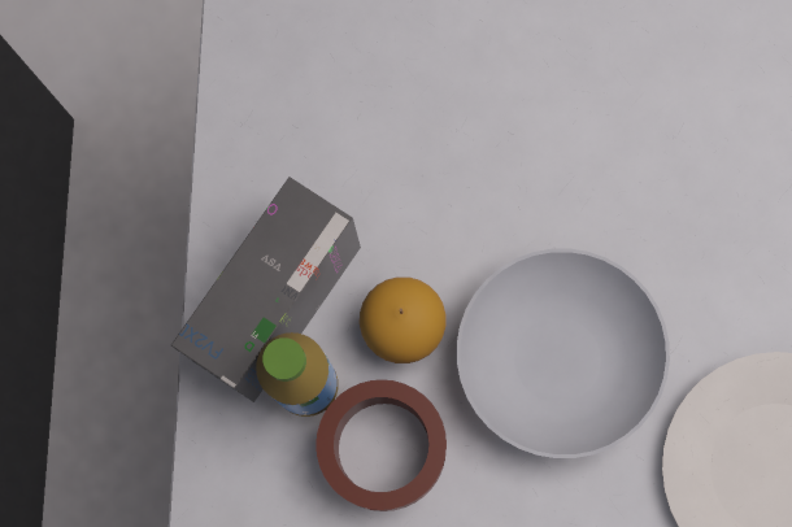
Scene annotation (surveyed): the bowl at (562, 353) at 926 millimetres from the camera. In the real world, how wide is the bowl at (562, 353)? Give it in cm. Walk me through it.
Depth = 92.6 cm (given)
Endpoints: (457, 353), (669, 353)
Size in pixels = 669 - 457 = 212 px
Focal length ≈ 1140 px
Physical size = depth * size in pixels / focal length = 92.6 * 212 / 1140 = 17.2 cm
